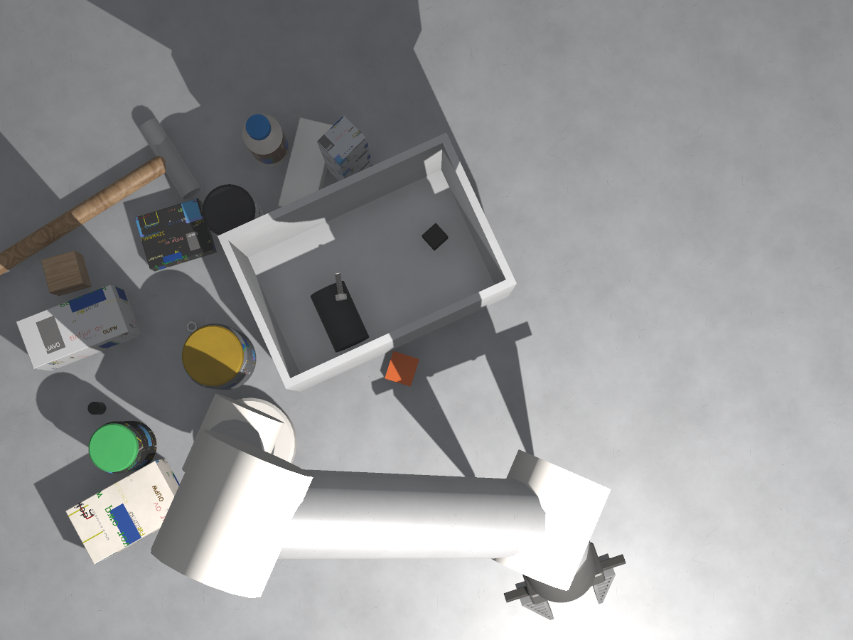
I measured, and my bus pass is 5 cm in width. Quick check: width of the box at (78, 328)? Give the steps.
Depth ≈ 162.3 cm
Opposite edges: (68, 301), (89, 356)
Apparent size = √((89 - 68)² + (356 - 301)²) = 59 px
Focal length ≈ 1280 px
Physical size = depth · apparent size / focal length = 162.3 · 59 / 1280 = 7.5 cm
